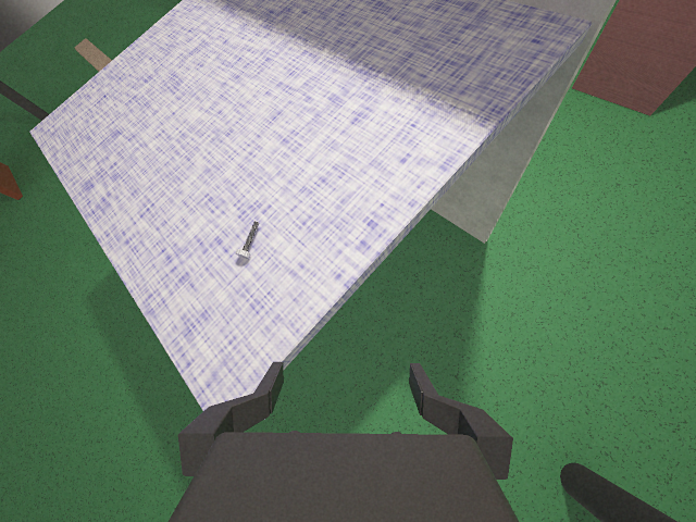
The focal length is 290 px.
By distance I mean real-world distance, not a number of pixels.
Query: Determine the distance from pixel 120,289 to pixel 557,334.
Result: Pixel 120,289 and pixel 557,334 are 188.7 cm apart.
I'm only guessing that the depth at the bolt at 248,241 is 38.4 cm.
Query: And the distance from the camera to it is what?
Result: The camera depth at the bolt at 248,241 is 38.8 cm.
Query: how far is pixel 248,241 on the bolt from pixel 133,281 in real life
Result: The segment joining pixel 248,241 on the bolt and pixel 133,281 has a length of 19.7 cm.
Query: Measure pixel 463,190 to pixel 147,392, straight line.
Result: The direct distance between pixel 463,190 and pixel 147,392 works out to 146.9 cm.
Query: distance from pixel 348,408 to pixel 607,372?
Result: As the crow flies, pixel 348,408 to pixel 607,372 is 81.8 cm.
